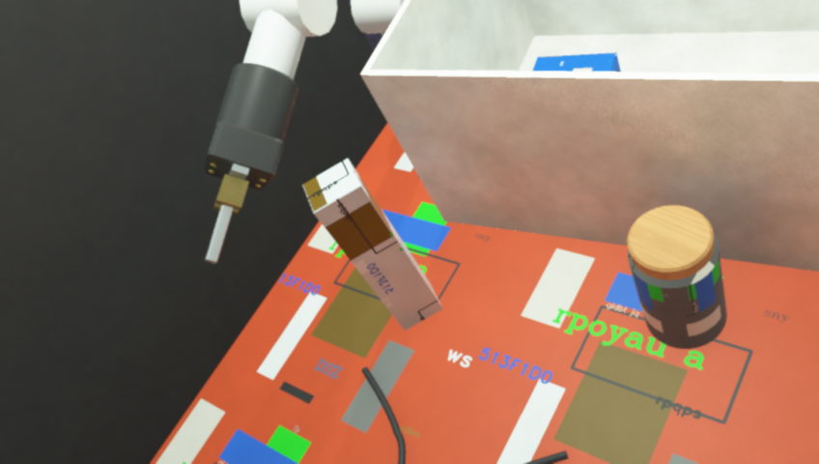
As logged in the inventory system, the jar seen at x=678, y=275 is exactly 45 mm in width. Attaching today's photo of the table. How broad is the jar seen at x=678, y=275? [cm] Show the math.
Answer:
True size = 4.5 cm (as stated)
Answer: 4.5 cm
